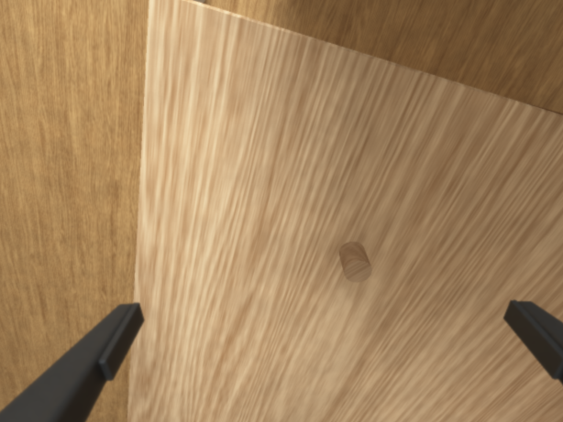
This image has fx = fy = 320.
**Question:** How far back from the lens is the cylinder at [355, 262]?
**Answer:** about 322 millimeters

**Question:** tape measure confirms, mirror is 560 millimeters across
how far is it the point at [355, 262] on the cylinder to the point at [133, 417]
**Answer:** about 483 millimeters

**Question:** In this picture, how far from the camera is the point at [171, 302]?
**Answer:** about 398 millimeters

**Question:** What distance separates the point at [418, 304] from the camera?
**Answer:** about 397 millimeters

